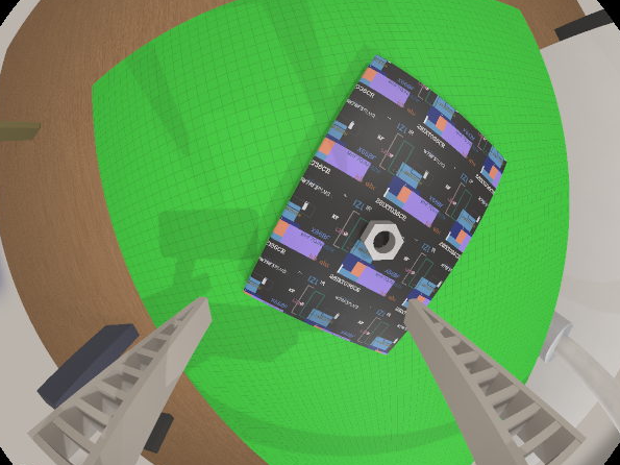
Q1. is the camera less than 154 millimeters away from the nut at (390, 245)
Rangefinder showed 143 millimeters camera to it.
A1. Yes

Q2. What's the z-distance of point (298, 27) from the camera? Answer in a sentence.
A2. The depth of point (298, 27) is 125 millimeters.

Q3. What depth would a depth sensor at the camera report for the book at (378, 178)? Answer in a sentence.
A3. The distance from the camera to the book at (378, 178) is 139 millimeters.

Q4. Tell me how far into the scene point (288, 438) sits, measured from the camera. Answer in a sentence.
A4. The depth of point (288, 438) is 228 millimeters.

